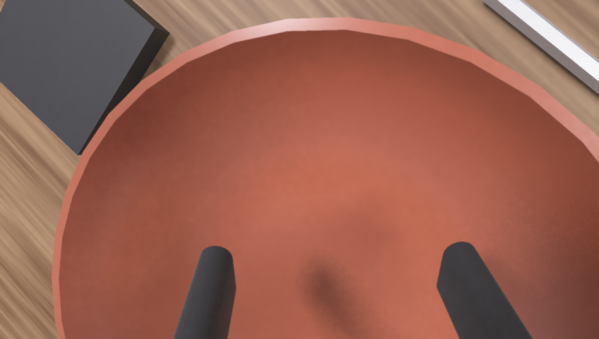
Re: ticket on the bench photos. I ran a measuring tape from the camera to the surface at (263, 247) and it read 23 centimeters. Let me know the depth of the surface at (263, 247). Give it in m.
0.23 meters.
